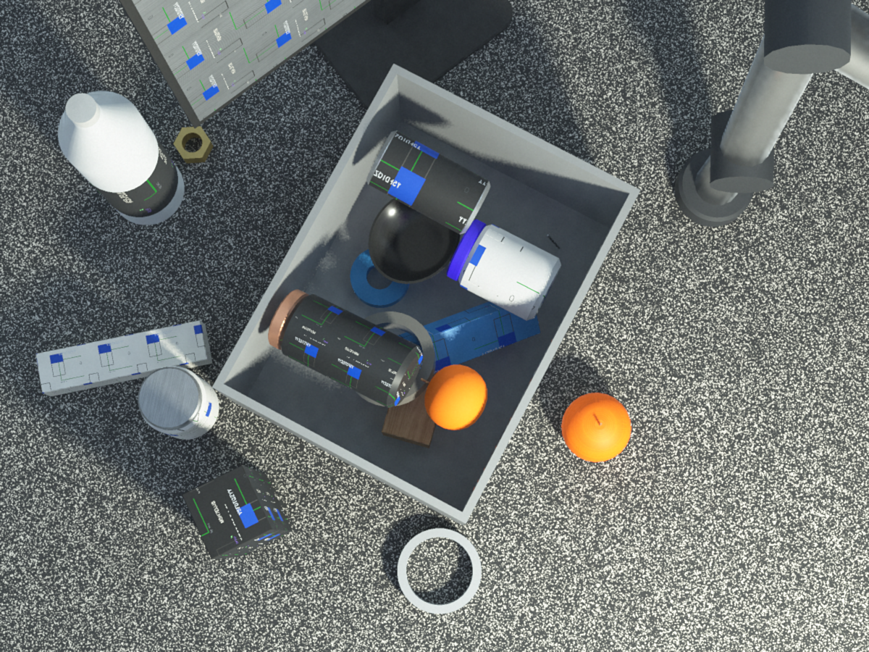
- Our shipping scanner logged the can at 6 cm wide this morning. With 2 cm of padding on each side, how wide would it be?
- 10 cm
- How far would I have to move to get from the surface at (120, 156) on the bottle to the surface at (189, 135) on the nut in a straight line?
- 23 cm
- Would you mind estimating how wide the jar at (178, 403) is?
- 7 cm
